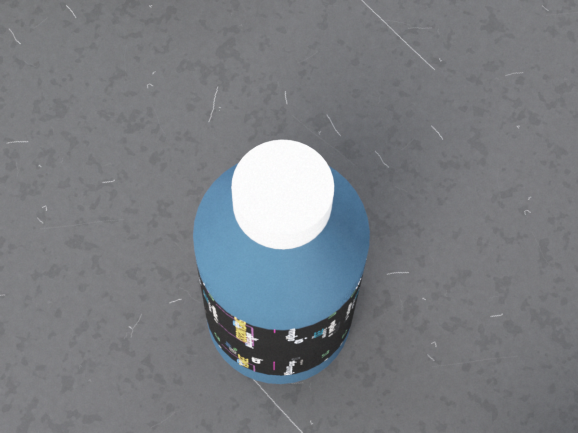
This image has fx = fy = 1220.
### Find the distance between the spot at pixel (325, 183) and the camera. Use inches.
14.2 inches

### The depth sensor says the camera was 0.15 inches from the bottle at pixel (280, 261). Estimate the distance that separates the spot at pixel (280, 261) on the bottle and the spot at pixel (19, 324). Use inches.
6.1 inches

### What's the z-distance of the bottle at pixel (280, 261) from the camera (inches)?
About 14.7 inches, going by the photo. Is 0.15 inches a typo?

